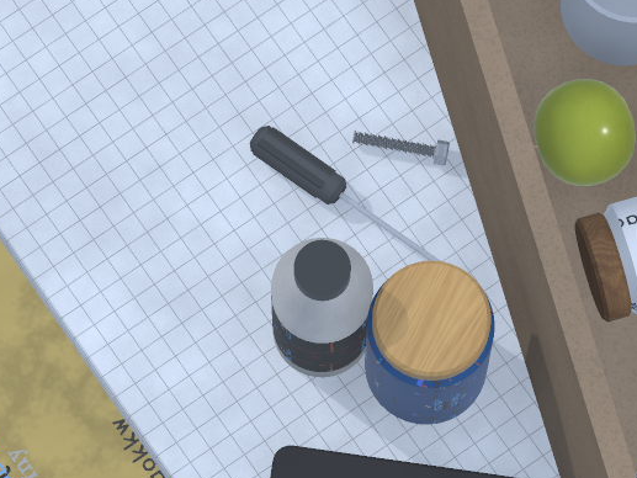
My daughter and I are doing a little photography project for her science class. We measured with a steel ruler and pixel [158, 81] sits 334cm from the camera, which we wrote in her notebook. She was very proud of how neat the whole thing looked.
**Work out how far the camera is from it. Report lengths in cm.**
334cm

